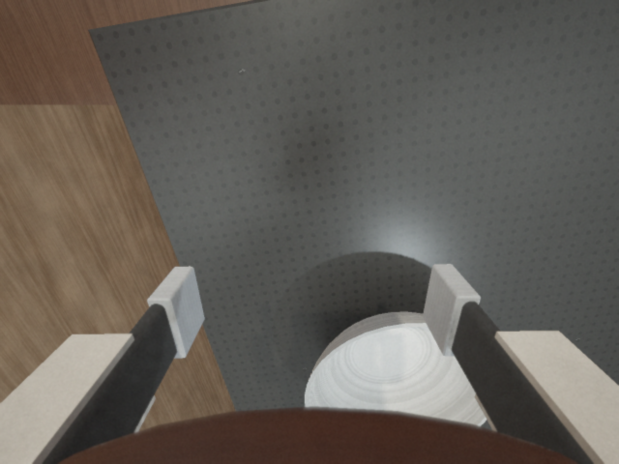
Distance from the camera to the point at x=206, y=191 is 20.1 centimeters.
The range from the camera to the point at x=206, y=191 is 20.1 centimeters.
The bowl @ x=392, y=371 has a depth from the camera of 27.1 centimeters.
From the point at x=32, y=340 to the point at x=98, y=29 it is 49.6 centimeters.
